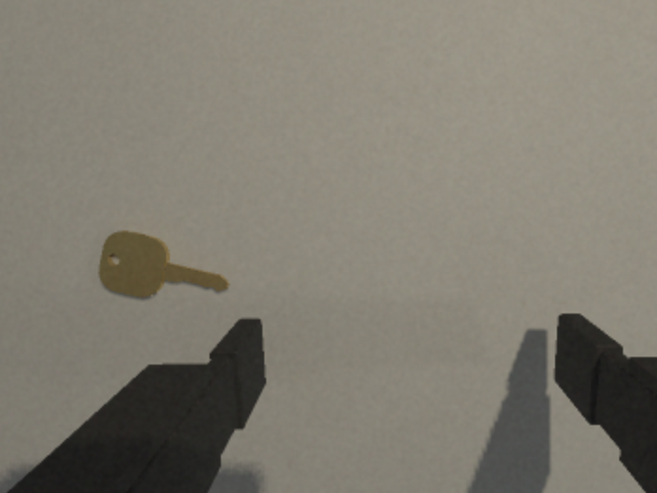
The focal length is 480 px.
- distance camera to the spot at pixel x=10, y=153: 177 millimeters
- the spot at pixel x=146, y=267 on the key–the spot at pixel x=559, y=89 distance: 159 millimeters
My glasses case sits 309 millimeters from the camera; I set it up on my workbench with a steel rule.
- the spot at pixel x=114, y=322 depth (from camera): 179 millimeters
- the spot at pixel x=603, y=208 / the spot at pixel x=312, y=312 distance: 114 millimeters
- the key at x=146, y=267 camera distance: 174 millimeters
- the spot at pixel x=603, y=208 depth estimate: 169 millimeters
